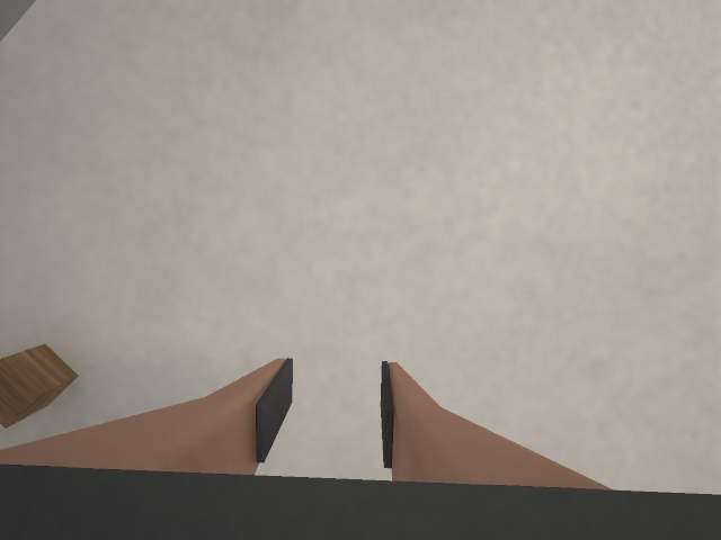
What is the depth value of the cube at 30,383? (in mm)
182
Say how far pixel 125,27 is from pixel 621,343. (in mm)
309
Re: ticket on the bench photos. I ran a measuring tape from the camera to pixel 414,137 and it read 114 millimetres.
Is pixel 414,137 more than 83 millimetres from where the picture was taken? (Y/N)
Y
